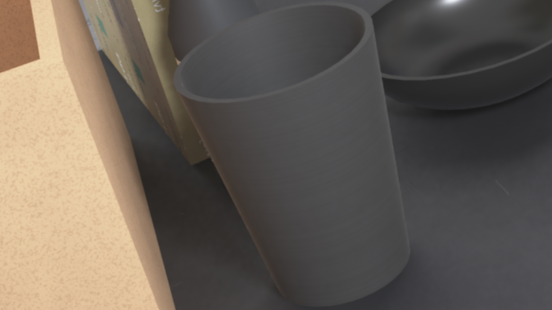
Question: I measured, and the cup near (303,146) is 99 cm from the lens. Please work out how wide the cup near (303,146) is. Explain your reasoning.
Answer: Distance from the camera = 99.0 cm (from the question)
Edge pixels: (218, 170), (392, 142)
Apparent size = √((392 − 218)² + (170 − 142)²) = 176 px
Focal length ≈ 1840 px
Actual size = distance from the camera × apparent size ÷ focal length = 99.0 × 176 ÷ 1840 = 9.5 cm
